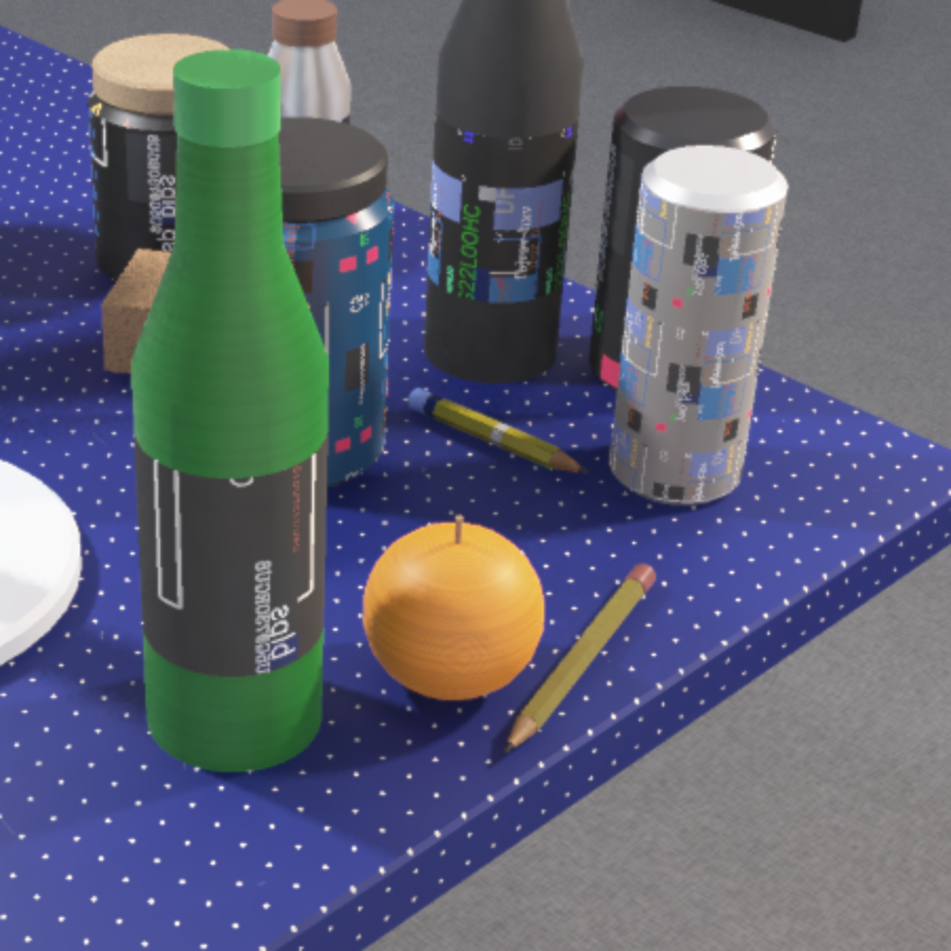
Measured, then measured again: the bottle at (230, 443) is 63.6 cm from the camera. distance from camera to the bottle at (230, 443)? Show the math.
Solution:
Depth = 63.6 cm (from the question)
There's nothing to calculate: the depth is 63.6 cm.
